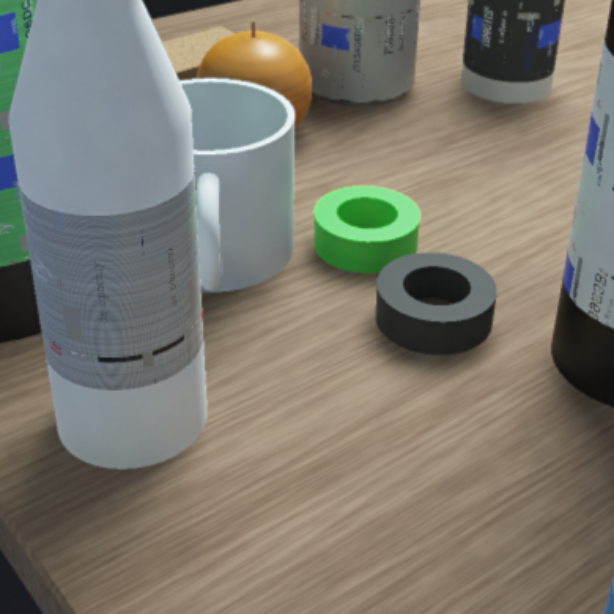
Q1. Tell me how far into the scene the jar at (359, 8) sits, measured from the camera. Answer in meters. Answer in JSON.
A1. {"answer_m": 0.651}

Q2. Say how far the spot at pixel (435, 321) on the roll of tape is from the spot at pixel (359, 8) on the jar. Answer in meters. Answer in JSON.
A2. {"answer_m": 0.258}

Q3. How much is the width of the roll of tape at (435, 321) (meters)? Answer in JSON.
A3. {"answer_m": 0.053}

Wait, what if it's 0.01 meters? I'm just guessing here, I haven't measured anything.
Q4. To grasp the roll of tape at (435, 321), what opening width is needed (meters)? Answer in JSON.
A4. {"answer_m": 0.053}

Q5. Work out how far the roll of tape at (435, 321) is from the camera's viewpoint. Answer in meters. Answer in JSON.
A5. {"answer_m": 0.472}

